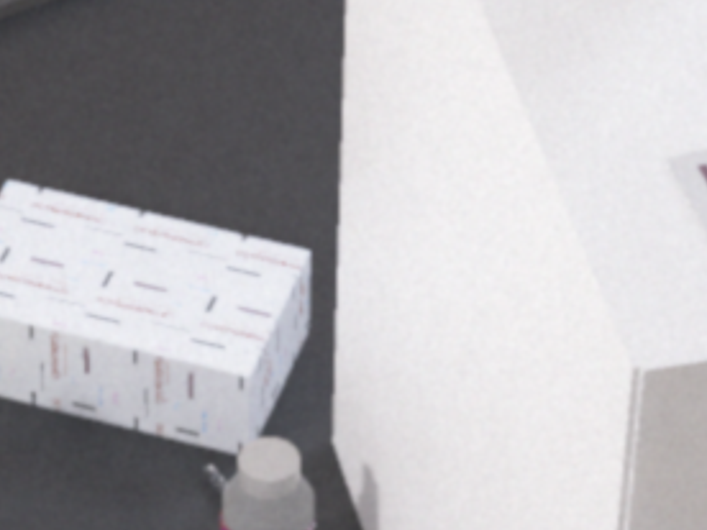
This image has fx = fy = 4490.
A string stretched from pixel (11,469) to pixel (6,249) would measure 0.4 ft.
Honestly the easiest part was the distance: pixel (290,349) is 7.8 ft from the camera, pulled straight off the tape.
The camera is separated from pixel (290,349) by 7.8 ft.
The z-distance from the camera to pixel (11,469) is 7.6 ft.
